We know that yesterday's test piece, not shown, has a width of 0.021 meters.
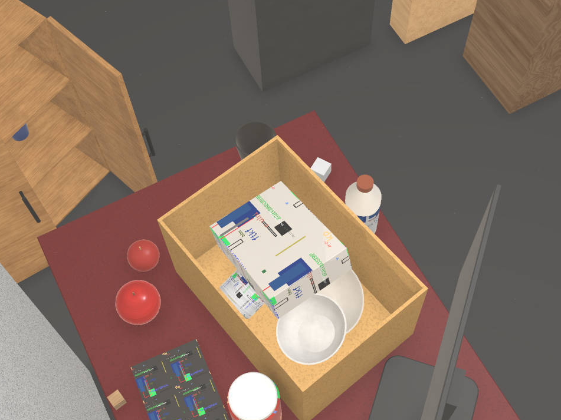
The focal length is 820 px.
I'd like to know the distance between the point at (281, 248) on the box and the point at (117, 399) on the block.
The distance is about 0.4 meters.

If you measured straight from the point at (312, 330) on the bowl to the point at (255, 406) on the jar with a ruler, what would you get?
Close to 0.17 meters.

